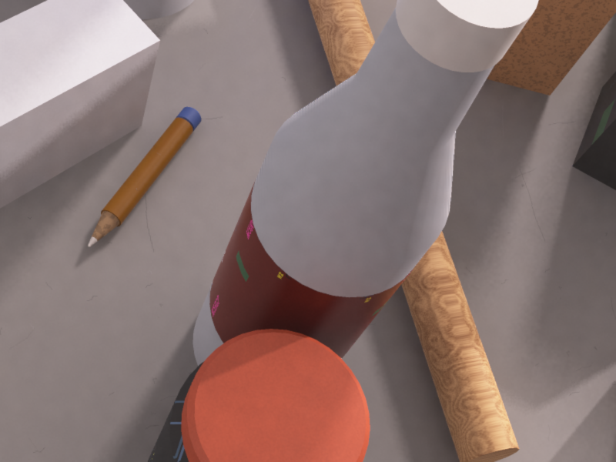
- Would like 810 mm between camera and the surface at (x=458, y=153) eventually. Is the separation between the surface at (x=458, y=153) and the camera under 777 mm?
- Yes
